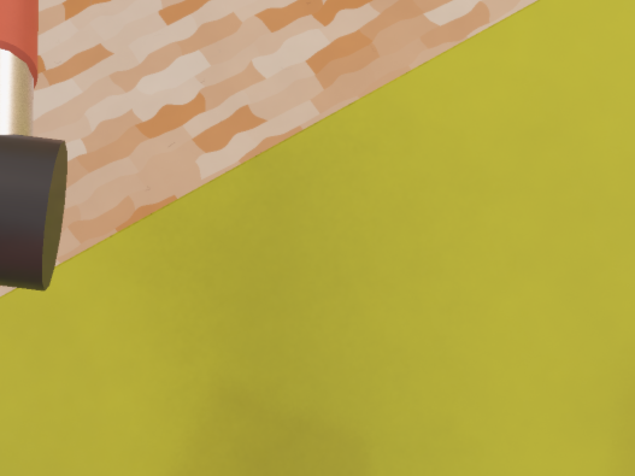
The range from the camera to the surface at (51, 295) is 1.64 m.
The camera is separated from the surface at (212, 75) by 2.55 m.
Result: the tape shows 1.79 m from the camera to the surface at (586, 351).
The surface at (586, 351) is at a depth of 1.79 m.
